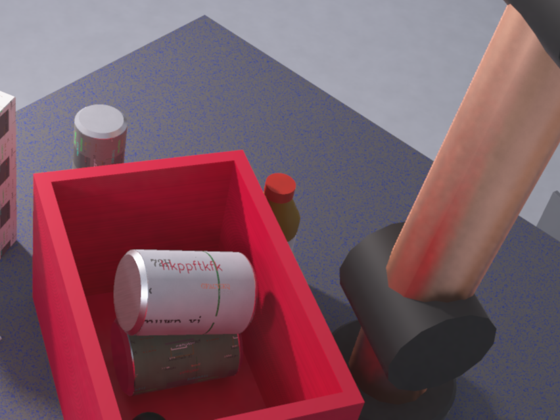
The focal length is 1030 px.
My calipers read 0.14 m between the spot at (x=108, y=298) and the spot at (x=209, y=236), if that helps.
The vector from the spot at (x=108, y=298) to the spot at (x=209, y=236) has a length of 0.14 m.
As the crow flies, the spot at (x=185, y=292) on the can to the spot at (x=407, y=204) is 0.51 m.
